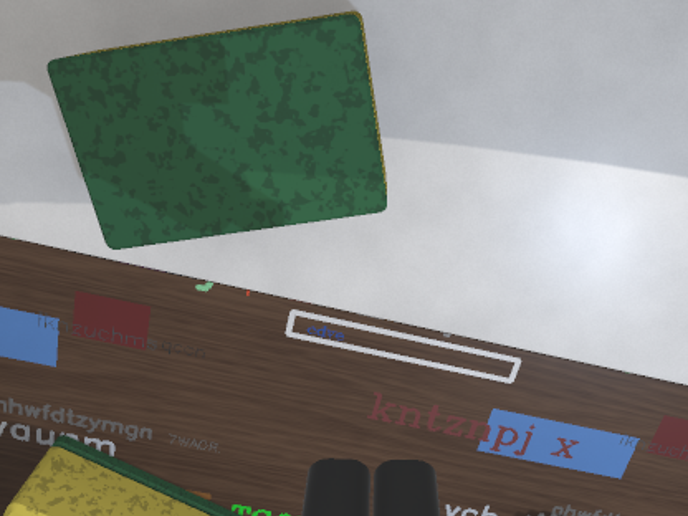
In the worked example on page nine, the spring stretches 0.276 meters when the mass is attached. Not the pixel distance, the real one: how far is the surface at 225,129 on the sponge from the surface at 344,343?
Close to 0.098 meters.
